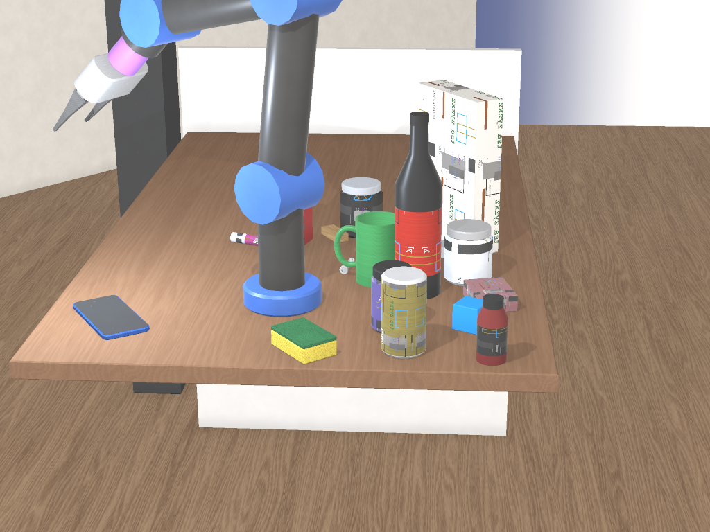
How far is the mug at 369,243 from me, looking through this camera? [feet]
6.8

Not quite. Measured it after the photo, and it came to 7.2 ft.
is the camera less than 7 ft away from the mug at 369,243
nope

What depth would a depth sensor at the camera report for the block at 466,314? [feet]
6.6

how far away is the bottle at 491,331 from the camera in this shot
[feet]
6.2

